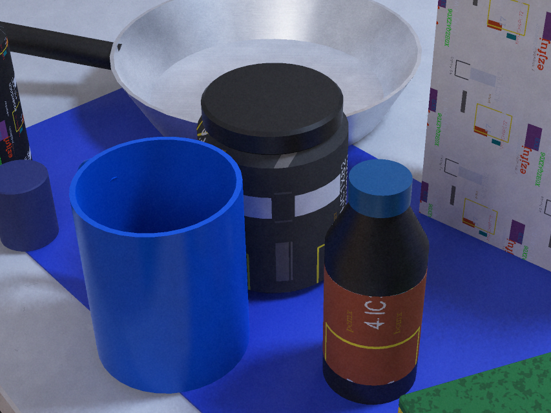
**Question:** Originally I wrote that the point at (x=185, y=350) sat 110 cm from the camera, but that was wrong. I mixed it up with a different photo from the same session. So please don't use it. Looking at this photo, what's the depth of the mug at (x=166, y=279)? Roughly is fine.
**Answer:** 47 cm

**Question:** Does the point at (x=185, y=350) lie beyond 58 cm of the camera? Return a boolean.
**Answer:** false

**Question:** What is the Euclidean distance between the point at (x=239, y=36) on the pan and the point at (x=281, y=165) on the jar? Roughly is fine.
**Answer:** 34 cm

